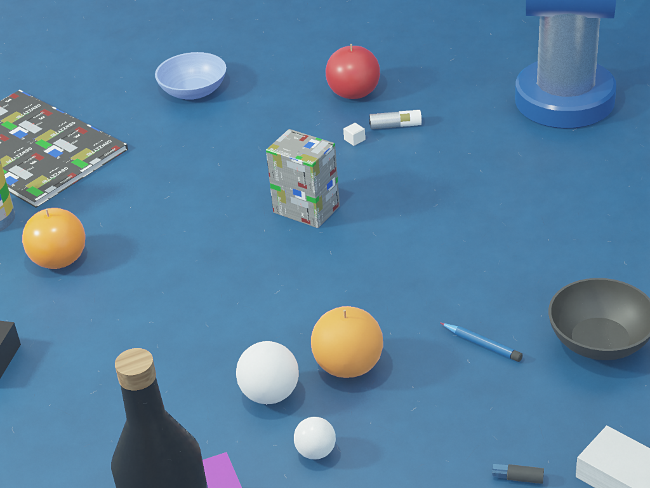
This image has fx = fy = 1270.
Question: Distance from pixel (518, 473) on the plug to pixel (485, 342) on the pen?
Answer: approx. 0.19 m

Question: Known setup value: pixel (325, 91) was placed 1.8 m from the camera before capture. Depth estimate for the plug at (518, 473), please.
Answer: approx. 1.23 m

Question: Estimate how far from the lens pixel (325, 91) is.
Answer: 1.8 m

